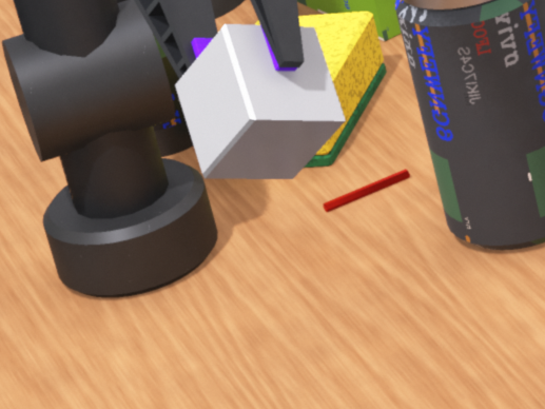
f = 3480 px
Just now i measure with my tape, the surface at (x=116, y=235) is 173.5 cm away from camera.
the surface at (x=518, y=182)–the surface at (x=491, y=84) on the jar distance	5.4 cm
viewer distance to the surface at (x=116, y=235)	173.5 cm
